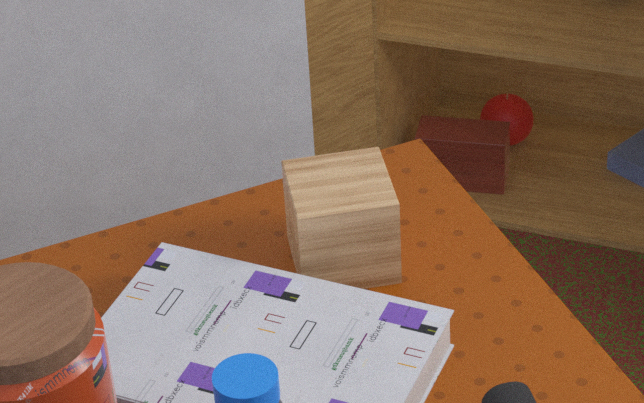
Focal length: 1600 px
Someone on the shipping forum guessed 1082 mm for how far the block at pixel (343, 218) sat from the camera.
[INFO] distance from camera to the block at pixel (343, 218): 935 mm
